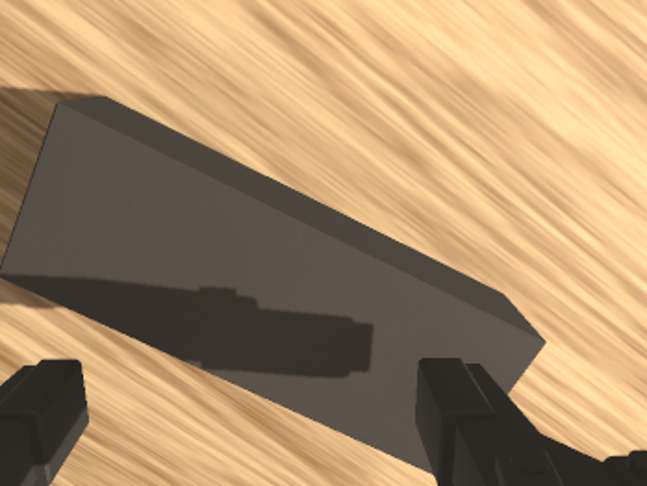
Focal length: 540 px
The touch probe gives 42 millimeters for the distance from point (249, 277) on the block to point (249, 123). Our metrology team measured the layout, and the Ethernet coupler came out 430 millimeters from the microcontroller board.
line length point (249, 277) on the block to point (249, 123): 42 millimeters
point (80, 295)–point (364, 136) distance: 78 millimeters
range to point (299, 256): 117 millimeters
